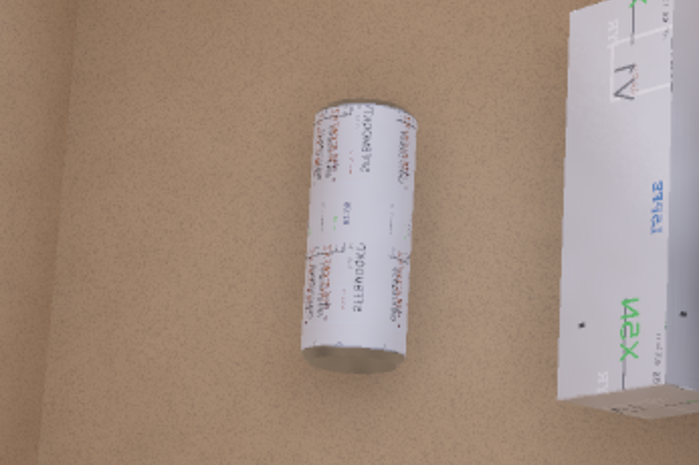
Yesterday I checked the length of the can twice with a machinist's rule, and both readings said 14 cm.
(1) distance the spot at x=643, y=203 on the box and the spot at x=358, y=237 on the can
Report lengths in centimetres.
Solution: 15
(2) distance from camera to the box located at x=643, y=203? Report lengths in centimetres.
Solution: 121
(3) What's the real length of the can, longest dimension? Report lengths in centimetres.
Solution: 14
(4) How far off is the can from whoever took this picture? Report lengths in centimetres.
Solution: 124
